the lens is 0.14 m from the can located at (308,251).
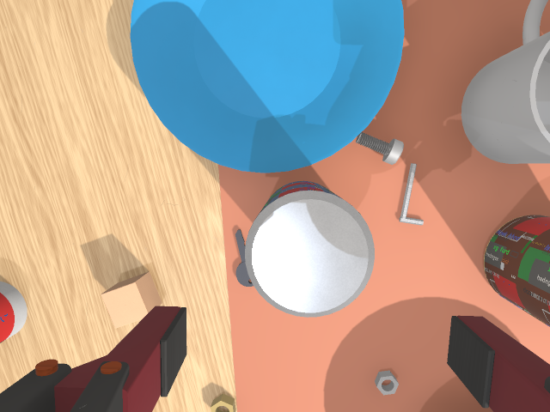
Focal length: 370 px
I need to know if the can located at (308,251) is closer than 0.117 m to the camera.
no
